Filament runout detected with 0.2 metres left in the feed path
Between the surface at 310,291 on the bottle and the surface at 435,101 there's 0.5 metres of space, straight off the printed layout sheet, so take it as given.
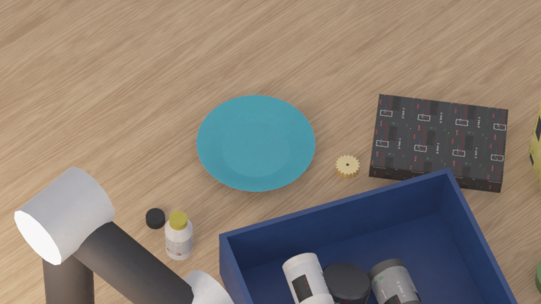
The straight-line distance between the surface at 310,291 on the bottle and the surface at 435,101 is 0.5 metres.
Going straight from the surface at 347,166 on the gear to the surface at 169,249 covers 0.4 metres.
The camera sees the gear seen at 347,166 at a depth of 3.1 metres.
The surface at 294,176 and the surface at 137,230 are 0.3 metres apart.
